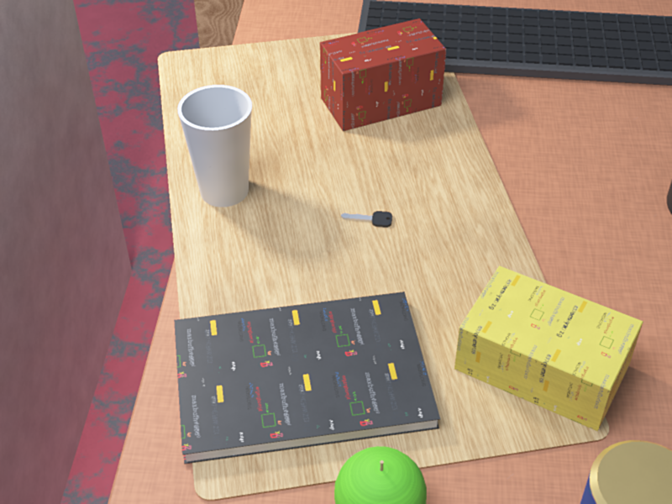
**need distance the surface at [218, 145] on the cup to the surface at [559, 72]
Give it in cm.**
In the real scene, the surface at [218, 145] on the cup and the surface at [559, 72] are separated by 43.6 centimeters, point to point.

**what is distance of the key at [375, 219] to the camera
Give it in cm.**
The distance from the camera to the key at [375, 219] is 99.3 centimeters.

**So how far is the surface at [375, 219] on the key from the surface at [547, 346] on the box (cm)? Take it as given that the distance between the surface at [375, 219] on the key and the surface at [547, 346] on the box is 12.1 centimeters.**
The segment joining the surface at [375, 219] on the key and the surface at [547, 346] on the box has a length of 12.1 centimeters.

